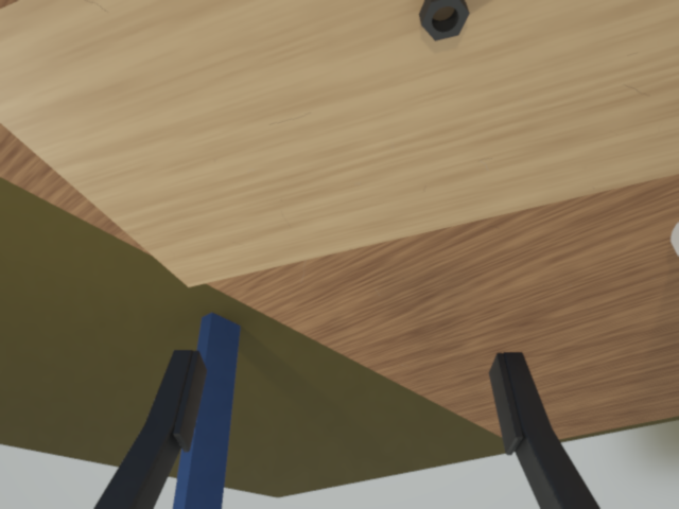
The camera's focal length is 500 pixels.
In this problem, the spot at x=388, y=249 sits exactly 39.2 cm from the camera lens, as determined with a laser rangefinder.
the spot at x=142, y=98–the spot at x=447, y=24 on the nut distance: 16.4 cm
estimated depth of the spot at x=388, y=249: 39.2 cm
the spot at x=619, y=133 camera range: 30.1 cm
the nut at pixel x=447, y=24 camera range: 23.8 cm
